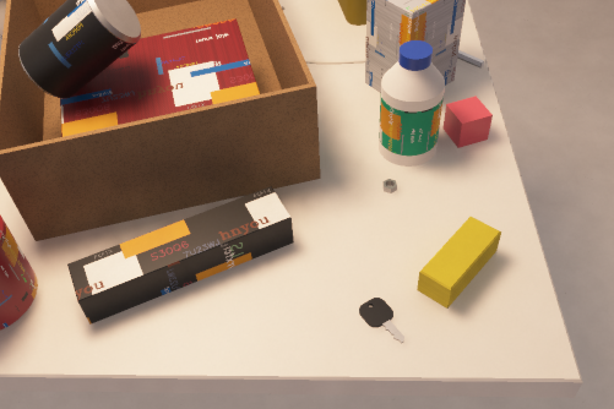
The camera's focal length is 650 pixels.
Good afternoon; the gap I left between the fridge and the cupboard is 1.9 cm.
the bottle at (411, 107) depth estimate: 61.9 cm
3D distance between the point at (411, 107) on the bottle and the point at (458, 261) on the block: 15.7 cm
